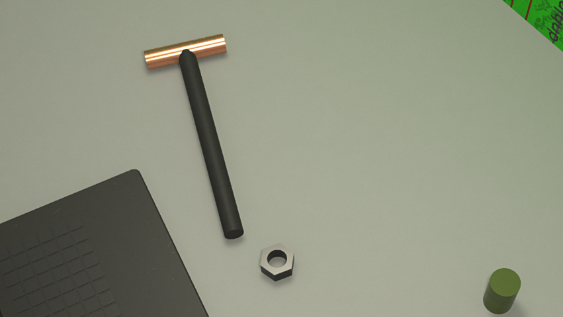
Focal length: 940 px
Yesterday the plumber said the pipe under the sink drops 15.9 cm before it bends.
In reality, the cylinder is 3.4 cm wide.
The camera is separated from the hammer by 123.4 cm.
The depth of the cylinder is 109.9 cm.
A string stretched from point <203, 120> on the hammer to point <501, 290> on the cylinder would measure 44.9 cm.
